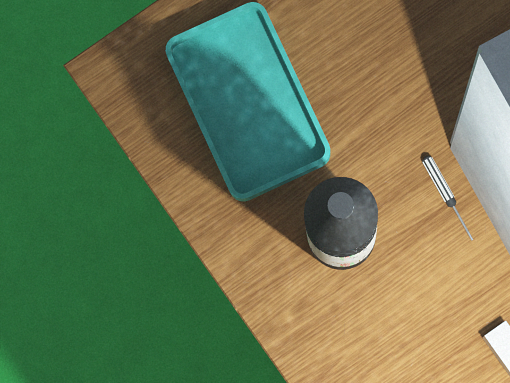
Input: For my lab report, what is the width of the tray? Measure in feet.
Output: 0.5 feet
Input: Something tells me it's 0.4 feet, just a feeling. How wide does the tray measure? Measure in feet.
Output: 0.5 feet
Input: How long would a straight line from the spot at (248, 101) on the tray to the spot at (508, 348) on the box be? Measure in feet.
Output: 1.5 feet
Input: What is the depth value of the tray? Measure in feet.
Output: 9 feet
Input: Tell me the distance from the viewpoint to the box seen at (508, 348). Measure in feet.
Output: 8.7 feet
